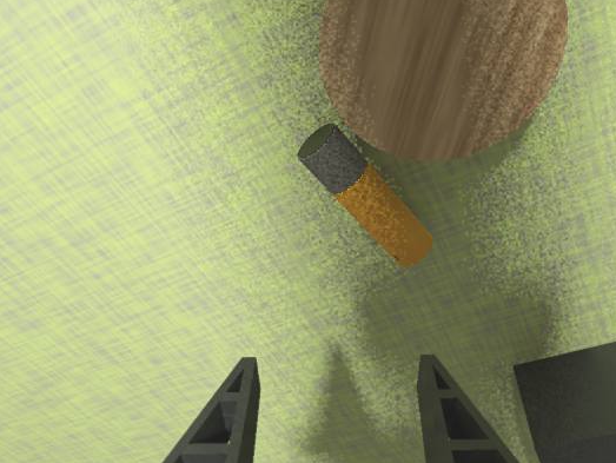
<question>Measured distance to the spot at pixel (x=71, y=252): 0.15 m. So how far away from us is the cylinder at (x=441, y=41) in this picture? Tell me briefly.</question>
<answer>That's 0.09 m.</answer>
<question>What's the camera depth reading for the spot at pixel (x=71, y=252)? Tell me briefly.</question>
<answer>That's given as 0.15 m.</answer>
